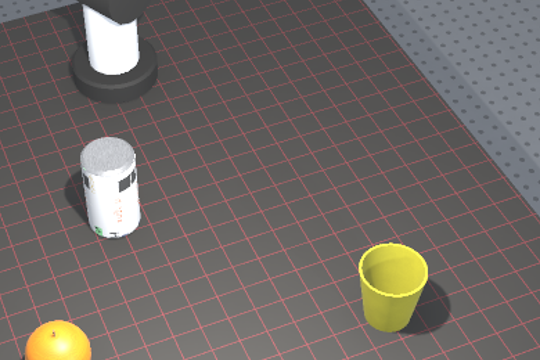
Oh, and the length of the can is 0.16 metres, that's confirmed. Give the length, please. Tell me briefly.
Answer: The span of the can along its longest direction is 0.16 metres.
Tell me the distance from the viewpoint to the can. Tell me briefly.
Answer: Relative to the camera, the can sits at a depth of 1.71 metres.
